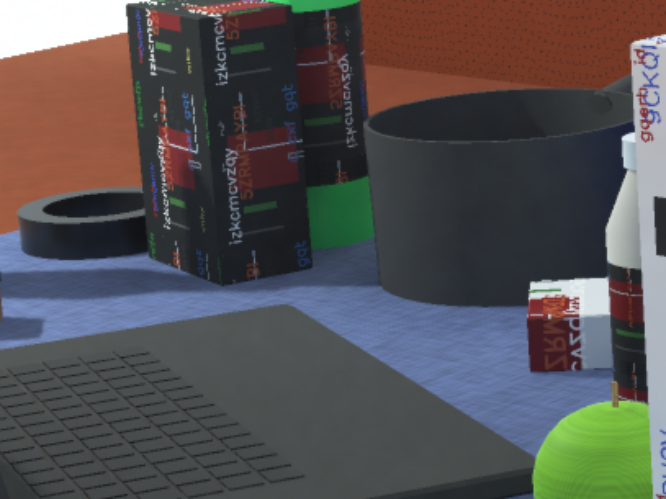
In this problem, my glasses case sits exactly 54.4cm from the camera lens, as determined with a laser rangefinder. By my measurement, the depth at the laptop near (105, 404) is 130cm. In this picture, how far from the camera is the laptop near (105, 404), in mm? 1300mm
